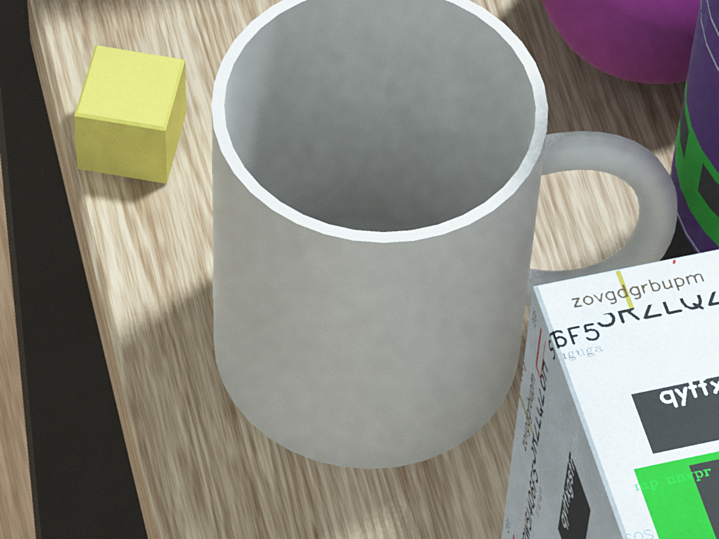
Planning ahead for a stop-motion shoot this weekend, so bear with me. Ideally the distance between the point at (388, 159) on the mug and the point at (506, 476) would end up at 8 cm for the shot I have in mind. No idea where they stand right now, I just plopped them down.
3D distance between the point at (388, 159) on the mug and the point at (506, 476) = 9 cm
